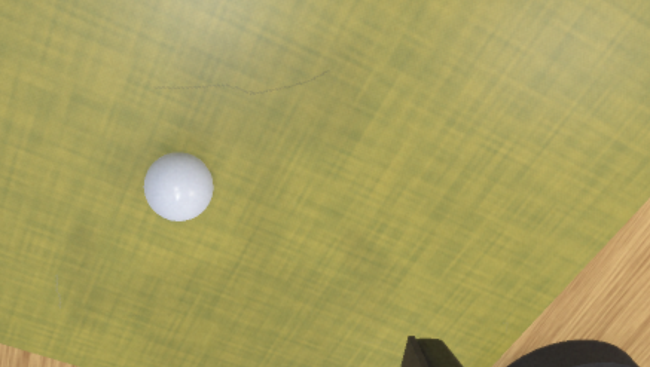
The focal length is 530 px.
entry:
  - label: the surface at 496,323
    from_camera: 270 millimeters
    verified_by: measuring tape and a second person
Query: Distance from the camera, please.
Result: 270 millimeters.
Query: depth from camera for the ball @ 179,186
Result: 182 millimeters.
